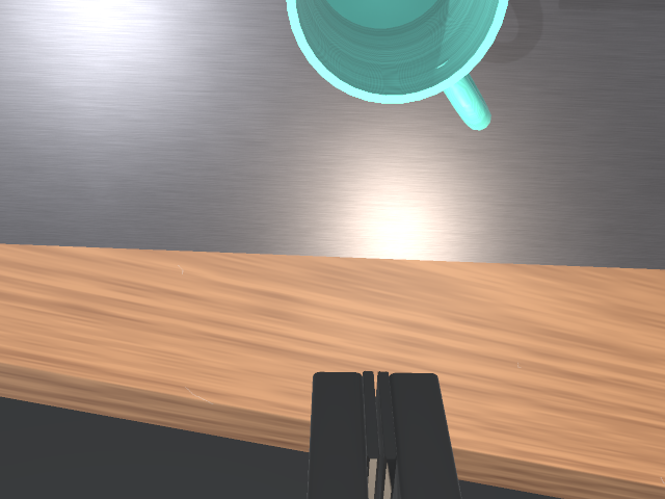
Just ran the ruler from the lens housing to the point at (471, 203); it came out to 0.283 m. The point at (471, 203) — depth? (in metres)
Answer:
The stated value is 0.283 m.
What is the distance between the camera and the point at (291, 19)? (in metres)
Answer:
The depth is 0.161 m.
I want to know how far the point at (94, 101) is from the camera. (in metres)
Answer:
It's 0.259 m away.
